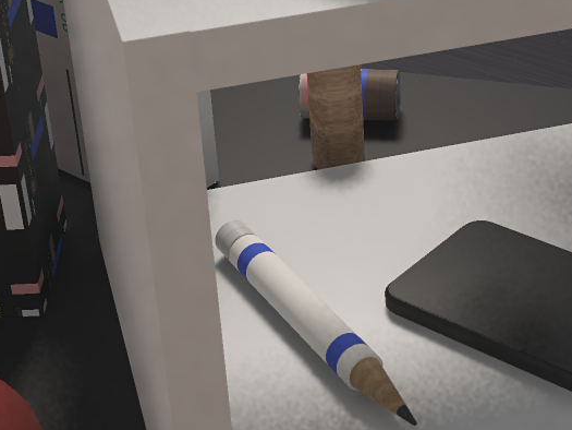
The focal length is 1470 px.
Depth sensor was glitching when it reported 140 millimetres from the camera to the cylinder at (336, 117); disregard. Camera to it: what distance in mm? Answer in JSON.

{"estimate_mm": 700}

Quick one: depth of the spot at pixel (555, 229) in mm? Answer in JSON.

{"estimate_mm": 633}

